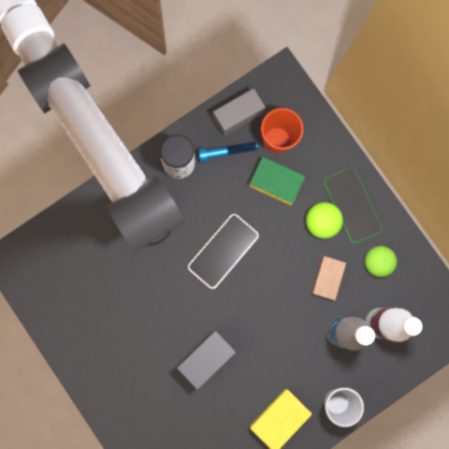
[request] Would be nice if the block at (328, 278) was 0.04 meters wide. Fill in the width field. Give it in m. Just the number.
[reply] 0.05
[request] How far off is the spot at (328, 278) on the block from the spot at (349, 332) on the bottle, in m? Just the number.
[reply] 0.18
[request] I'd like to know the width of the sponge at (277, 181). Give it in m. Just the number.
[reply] 0.06
